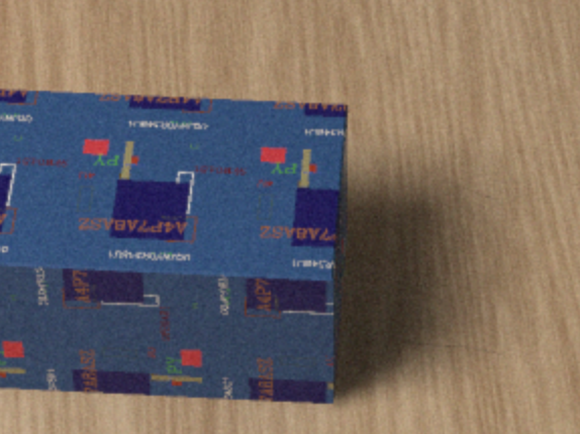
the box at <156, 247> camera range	93.2 centimetres
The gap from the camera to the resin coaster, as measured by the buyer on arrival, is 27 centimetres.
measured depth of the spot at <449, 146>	104.4 centimetres
